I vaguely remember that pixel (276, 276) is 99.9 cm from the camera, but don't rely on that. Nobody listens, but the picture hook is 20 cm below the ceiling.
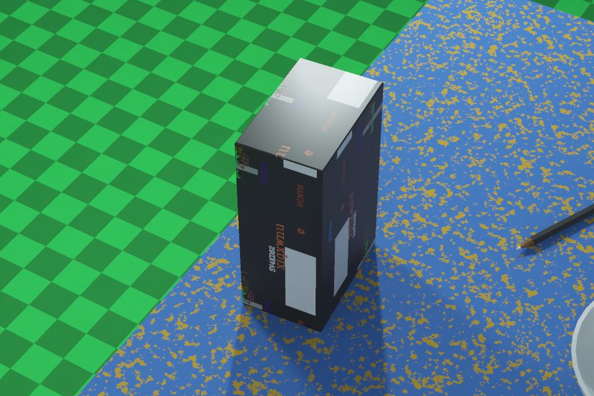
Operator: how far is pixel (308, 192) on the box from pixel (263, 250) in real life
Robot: 7.9 cm
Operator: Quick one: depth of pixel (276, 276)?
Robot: 94.5 cm
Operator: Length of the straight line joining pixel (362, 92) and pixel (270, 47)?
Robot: 129.2 cm
